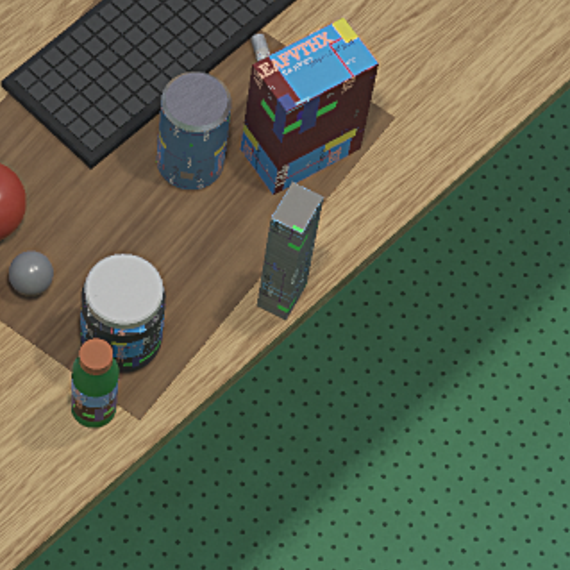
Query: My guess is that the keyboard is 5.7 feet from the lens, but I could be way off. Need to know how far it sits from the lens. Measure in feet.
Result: 8.9
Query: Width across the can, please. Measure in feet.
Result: 0.2
